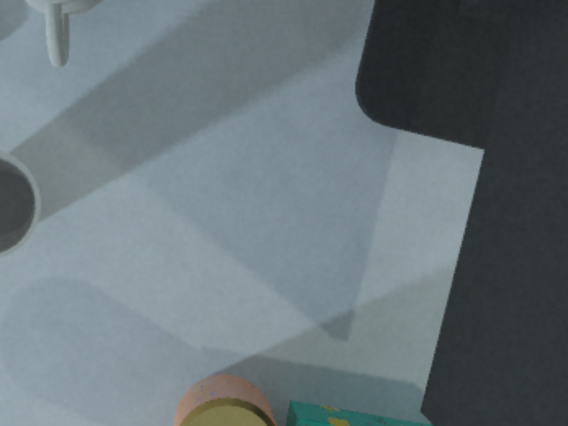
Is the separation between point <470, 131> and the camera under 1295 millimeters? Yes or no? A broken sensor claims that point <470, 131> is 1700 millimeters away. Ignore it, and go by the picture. yes
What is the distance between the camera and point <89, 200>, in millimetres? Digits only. 1081
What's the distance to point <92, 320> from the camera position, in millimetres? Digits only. 1083
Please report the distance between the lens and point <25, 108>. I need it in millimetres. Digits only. 1077
